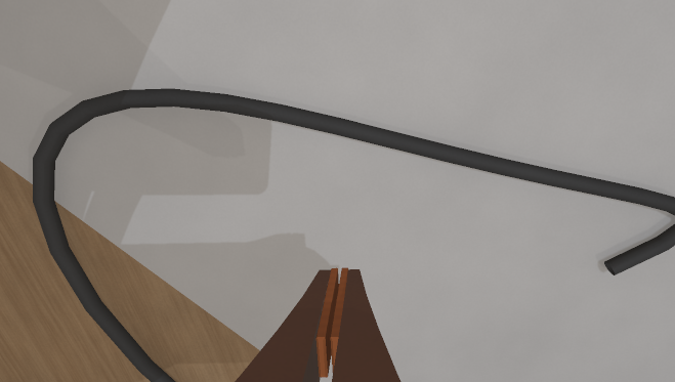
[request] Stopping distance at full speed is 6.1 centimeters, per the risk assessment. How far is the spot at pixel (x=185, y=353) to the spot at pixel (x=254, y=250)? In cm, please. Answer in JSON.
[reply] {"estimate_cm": 6.7}
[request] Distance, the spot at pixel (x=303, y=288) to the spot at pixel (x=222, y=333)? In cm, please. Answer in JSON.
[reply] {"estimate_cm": 4.6}
